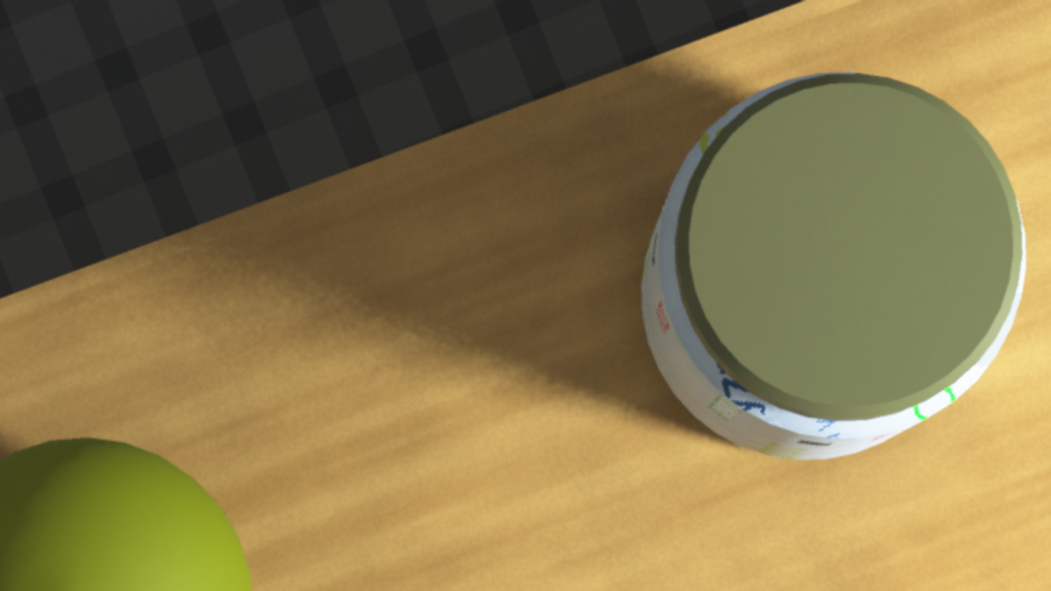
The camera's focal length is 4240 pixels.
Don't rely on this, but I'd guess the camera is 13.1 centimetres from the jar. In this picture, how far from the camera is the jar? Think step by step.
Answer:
Actual span: about 6.8 cm
Edge pixels: (662, 211), (1010, 326)
Apparent span = sqrt((1010 - 662)^2 + (326 - 211)^2) = 367 px
Distance = focal length * actual span / apparent span = 4240 * 6.8 / 367 = 78.6 cm
